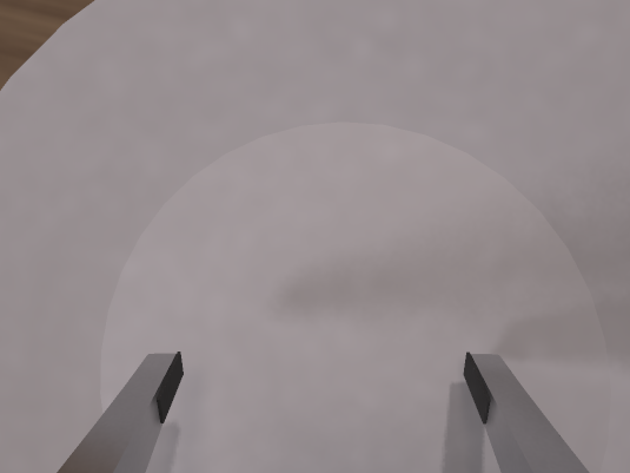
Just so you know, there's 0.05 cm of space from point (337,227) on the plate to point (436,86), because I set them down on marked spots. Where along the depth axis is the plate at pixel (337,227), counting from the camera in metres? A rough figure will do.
around 0.14 m
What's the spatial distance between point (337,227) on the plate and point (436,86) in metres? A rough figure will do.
About 0.05 m, going by the photo. Is 0.05 cm a typo?
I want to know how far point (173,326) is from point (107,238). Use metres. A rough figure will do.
around 0.03 m
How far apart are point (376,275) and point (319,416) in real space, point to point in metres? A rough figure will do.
around 0.04 m
